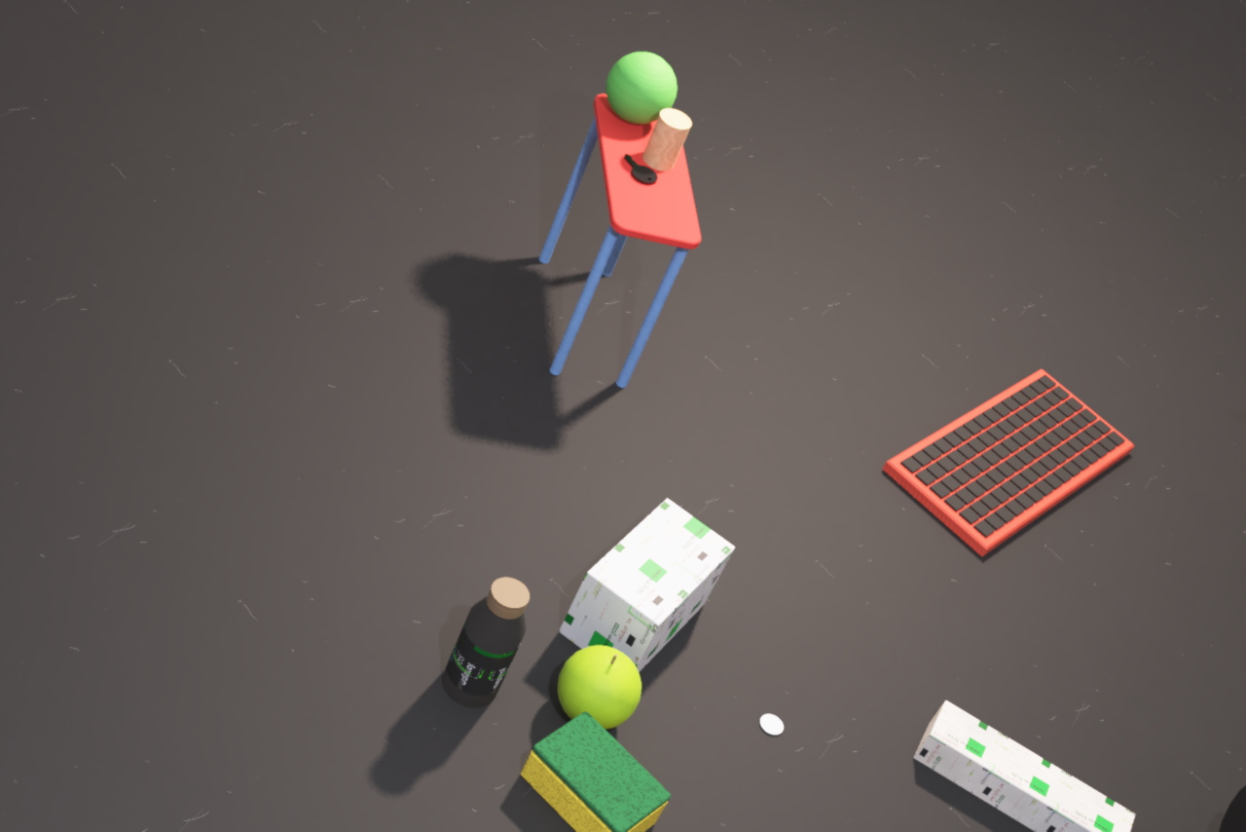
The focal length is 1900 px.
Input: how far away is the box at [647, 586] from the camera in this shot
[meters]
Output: 1.53 m
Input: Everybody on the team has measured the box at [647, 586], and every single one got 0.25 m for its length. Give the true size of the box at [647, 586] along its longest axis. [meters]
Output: 0.25 m
